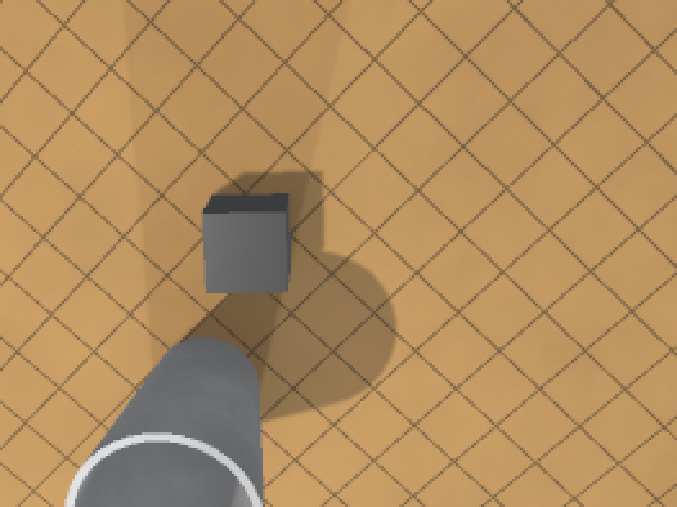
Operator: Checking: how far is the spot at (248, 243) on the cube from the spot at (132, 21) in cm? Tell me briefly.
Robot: About 10.4 cm.
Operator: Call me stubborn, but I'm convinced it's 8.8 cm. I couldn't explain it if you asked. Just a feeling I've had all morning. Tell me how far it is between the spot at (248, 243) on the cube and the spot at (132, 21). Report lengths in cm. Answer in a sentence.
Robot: I'd say 10.4 cm.
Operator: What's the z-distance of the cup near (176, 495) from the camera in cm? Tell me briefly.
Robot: Approximately 37.8 cm.
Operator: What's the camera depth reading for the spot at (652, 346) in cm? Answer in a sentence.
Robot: The depth is 41.8 cm.
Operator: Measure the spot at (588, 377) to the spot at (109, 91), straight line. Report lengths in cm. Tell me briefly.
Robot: Straight line: 24.2 cm.
